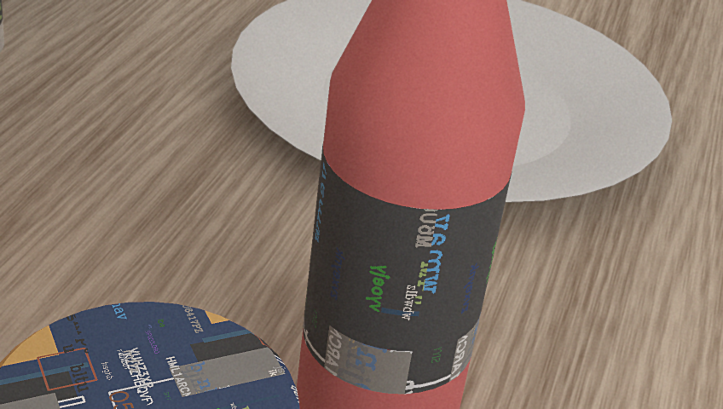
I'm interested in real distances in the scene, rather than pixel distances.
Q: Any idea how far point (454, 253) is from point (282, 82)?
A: Approx. 0.273 meters.
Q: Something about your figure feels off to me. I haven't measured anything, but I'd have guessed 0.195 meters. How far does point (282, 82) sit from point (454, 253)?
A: Approx. 0.273 meters.
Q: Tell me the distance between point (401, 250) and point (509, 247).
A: Approx. 0.186 meters.
